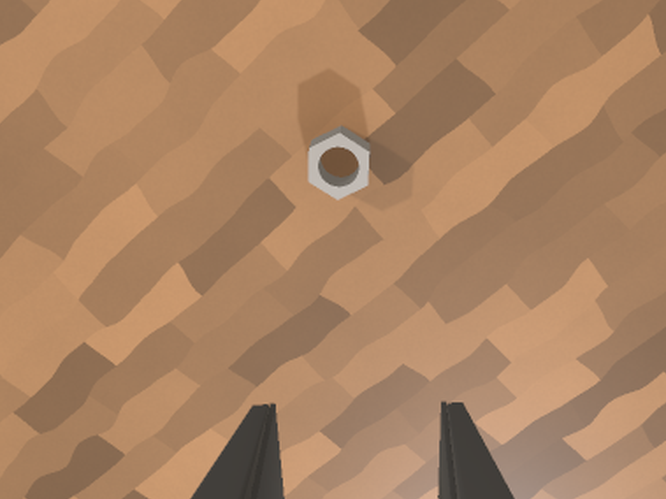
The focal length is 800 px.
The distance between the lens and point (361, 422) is 20.7 cm.
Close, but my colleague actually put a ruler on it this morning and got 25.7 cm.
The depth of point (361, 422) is 25.7 cm.
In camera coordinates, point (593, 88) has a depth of 21.1 cm.
